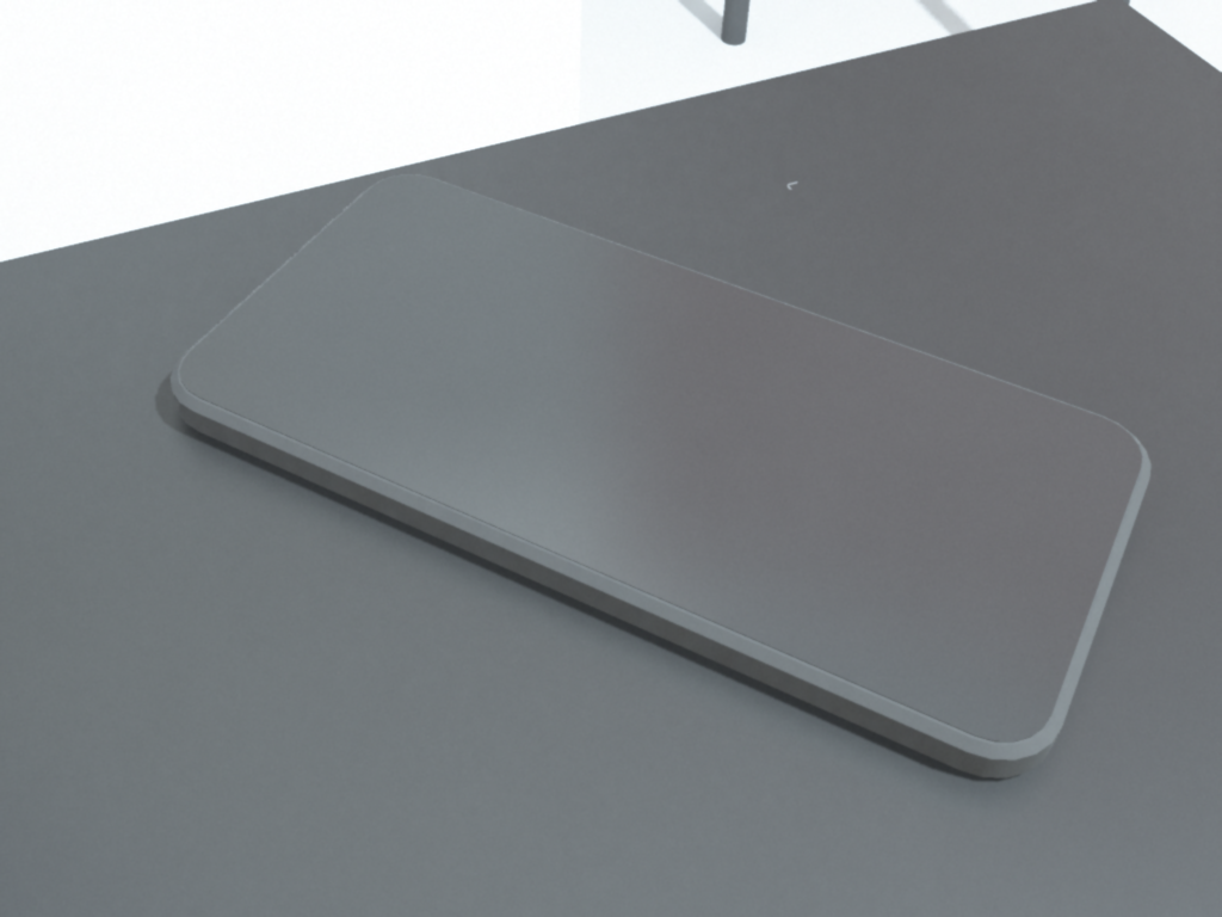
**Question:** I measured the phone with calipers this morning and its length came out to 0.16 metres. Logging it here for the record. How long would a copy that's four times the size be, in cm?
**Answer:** 64 cm

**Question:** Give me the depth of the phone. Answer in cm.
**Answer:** 23.6 cm

